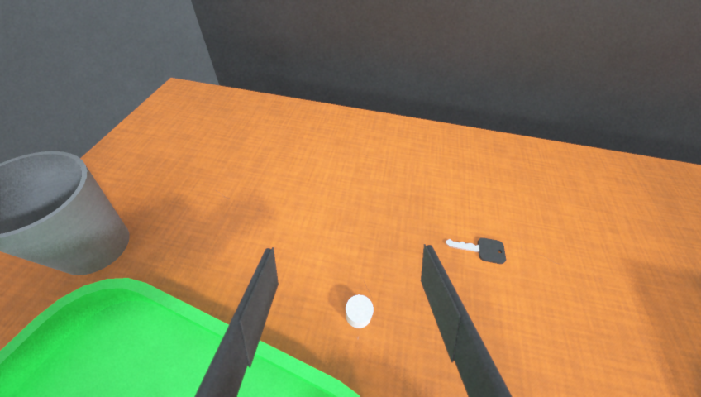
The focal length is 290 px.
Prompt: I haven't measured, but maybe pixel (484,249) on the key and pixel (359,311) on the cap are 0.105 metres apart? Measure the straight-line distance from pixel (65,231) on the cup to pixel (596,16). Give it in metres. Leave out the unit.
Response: 0.566

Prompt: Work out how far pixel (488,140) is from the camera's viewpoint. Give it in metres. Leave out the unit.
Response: 0.359

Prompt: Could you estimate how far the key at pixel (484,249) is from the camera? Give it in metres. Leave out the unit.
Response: 0.261

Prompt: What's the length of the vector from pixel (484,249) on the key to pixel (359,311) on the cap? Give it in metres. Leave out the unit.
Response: 0.129

